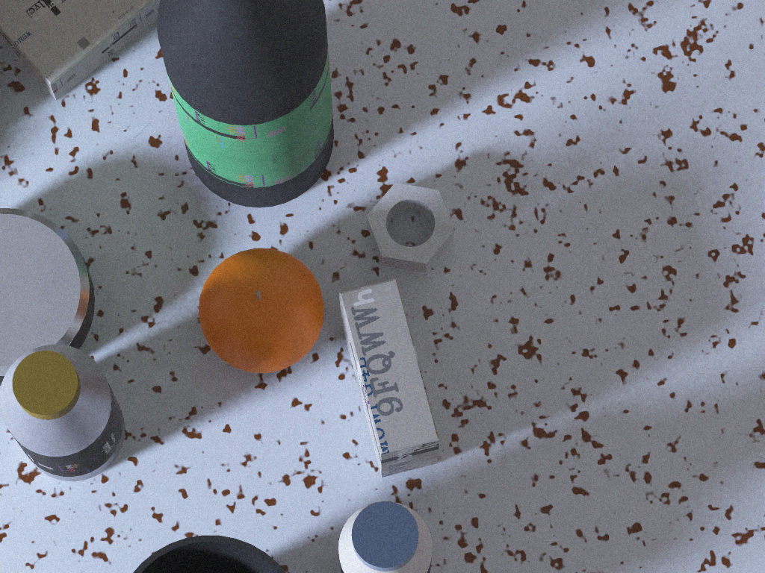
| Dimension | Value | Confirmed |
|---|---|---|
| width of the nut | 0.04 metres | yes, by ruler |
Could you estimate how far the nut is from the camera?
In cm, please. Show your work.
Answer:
True size = 4.0 cm (given)
Opposite edges: (367, 220), (454, 234)
Apparent size = √((454 - 367)² + (234 - 220)²) = 88 px
Focal length ≈ 2950 px
Depth = focal length × true size / apparent size = 2950 × 4.0 / 88 = 134.1 cm
